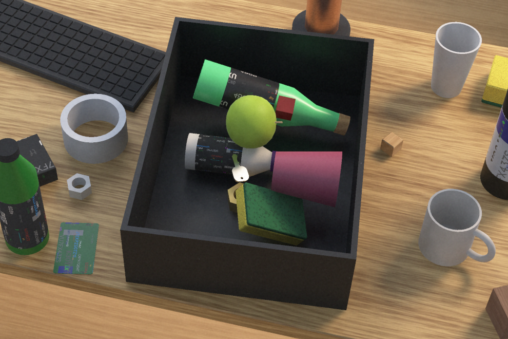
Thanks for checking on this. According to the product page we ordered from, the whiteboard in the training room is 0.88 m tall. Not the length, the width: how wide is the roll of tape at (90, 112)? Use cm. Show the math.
Depth ≈ 152.5 cm
Endpoints: (62, 131), (126, 125)
Size in the image = √((126 - 62)² + (131 - 125)²) = 64 px
Focal length ≈ 1050 px
Actual size = depth × size in the image / focal length = 152.5 × 64 / 1050 = 9.3 cm
